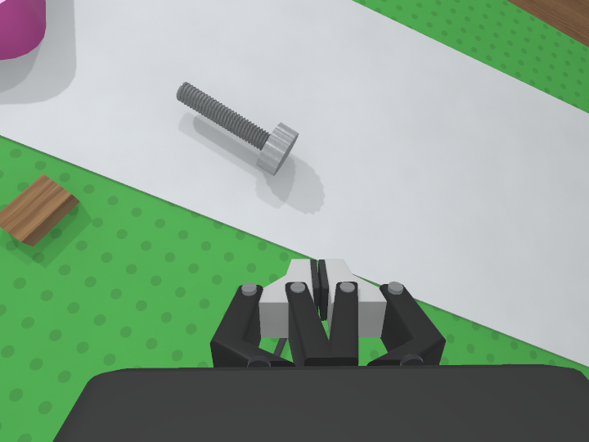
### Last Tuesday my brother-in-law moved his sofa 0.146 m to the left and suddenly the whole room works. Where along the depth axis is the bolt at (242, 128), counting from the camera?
0.194 m

